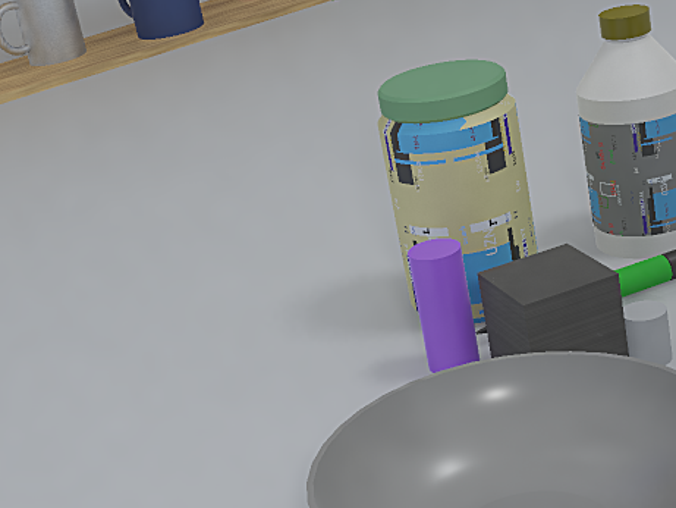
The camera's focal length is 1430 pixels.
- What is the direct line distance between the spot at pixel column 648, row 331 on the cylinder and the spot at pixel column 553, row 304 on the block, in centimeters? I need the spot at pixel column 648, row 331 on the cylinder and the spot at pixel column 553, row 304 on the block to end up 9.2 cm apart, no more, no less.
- 5.5 cm.
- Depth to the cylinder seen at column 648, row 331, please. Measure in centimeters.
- 74.1 cm.
